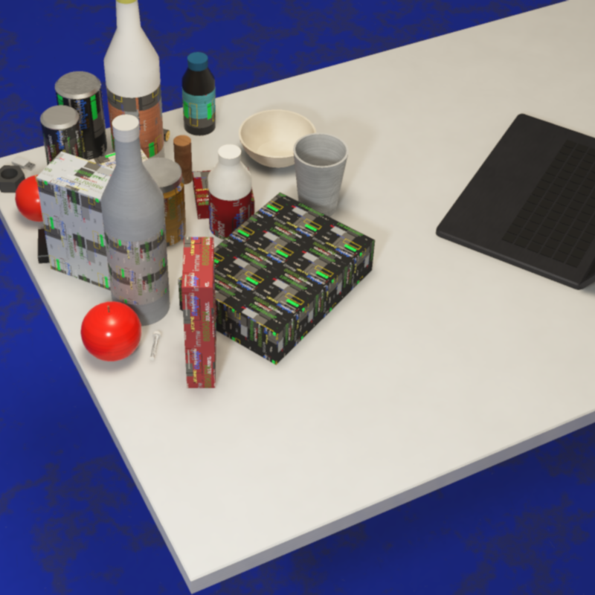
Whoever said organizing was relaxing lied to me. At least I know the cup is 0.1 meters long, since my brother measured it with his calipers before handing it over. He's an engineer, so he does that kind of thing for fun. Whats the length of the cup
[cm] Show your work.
True size ≈ 10.0 cm, as given
There's nothing to calculate: the length is 10.0 cm.
